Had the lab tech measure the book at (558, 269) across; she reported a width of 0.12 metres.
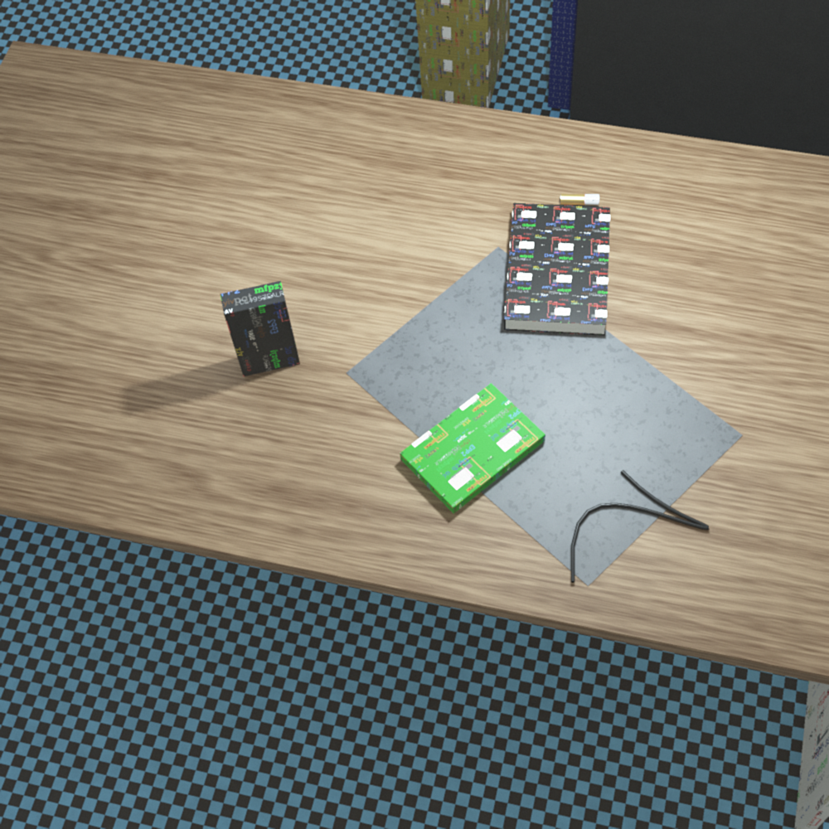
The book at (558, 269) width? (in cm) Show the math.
Actual size = 12.0 cm (your figure)
So the width is 12.0 cm.
